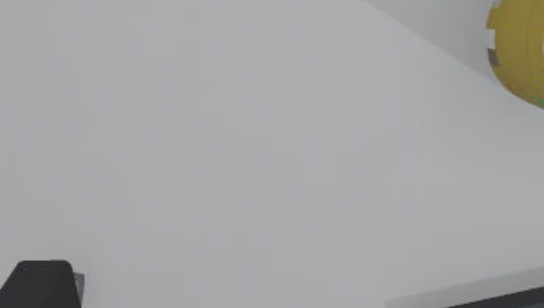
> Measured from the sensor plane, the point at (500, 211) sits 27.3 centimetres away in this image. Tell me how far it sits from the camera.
27.3 centimetres
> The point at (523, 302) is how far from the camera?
about 26.8 centimetres
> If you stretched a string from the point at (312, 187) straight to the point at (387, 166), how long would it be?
about 3.2 centimetres
